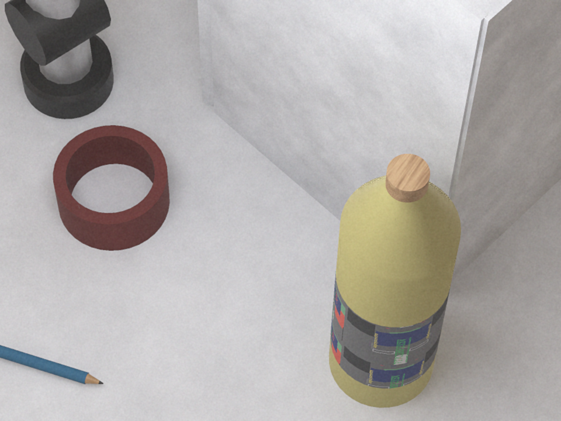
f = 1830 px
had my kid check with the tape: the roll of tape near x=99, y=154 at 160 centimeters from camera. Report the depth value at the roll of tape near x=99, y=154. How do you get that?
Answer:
Depth ≈ 160.0 cm (as stated)
No estimate is needed, so the answer is 160.0 cm.
